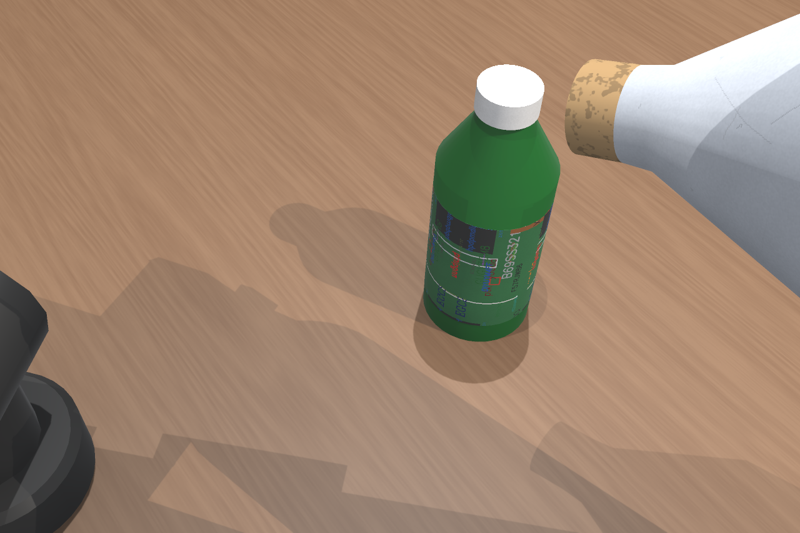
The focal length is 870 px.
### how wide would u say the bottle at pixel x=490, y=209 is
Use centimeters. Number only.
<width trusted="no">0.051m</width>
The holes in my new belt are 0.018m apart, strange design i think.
5.8

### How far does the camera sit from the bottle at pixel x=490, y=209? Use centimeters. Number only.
40.3

